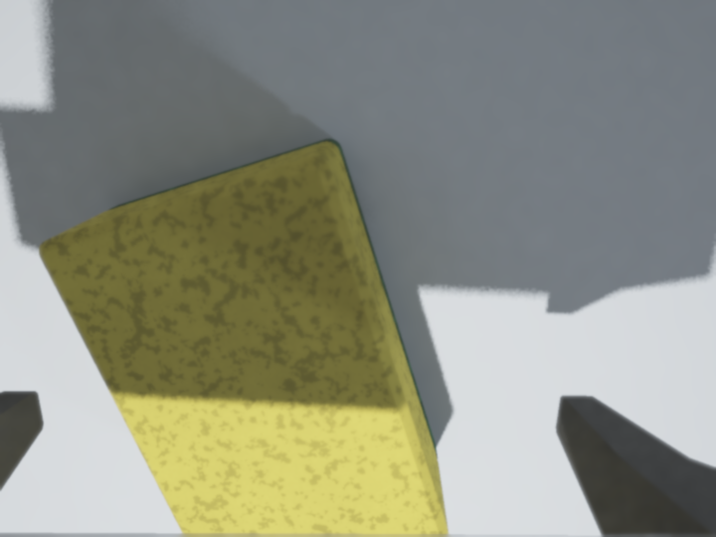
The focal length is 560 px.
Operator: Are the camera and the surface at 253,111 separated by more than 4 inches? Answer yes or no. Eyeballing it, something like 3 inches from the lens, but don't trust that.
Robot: Yes
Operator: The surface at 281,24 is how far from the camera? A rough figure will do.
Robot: Approximately 5 inches
